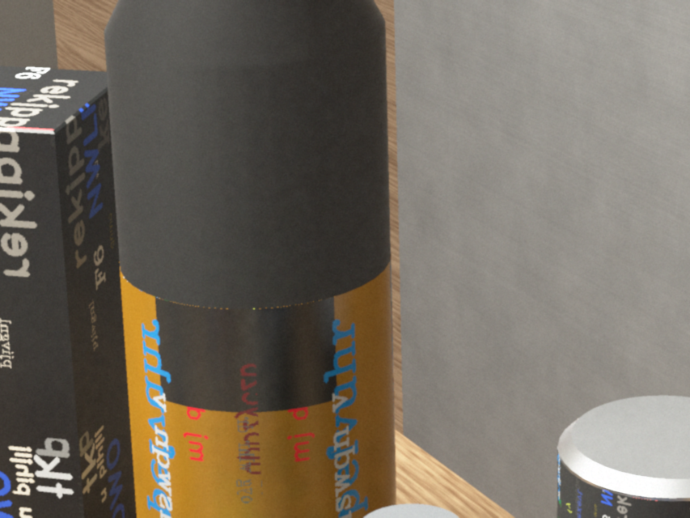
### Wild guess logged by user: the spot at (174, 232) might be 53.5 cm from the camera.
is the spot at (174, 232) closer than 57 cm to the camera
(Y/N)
N

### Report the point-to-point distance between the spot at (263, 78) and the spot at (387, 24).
The Euclidean distance from the spot at (263, 78) to the spot at (387, 24) measures 333.9 cm.

